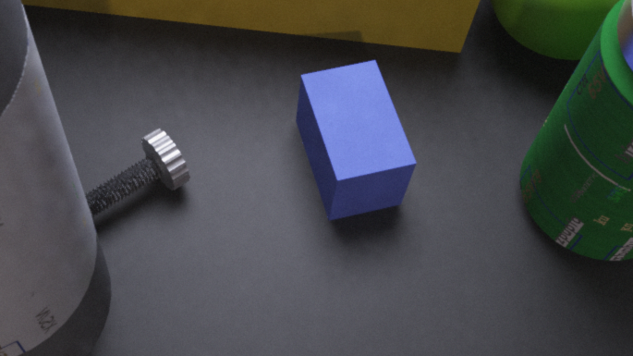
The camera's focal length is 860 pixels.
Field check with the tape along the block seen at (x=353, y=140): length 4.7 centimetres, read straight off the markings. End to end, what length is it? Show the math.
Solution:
True size = 4.7 cm (given)
No estimate is needed, so the answer is 4.7 cm.
